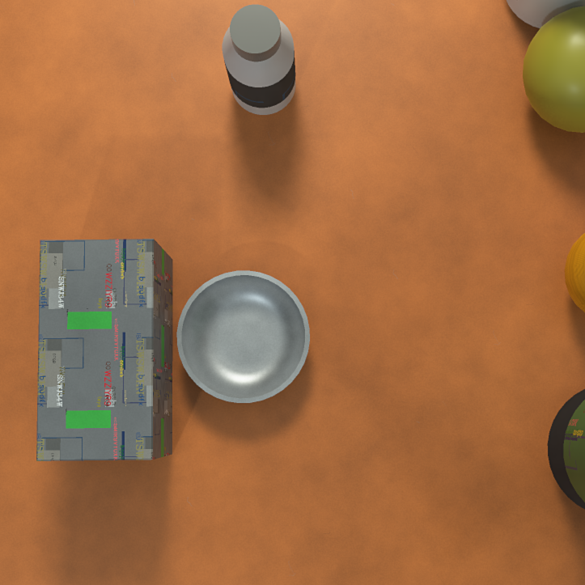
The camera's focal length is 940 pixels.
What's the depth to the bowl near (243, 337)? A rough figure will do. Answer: About 62 cm.
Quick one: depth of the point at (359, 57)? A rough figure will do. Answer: About 65 cm.
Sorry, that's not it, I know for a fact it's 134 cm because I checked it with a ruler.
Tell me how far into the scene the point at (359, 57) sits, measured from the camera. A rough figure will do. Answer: 134 cm.
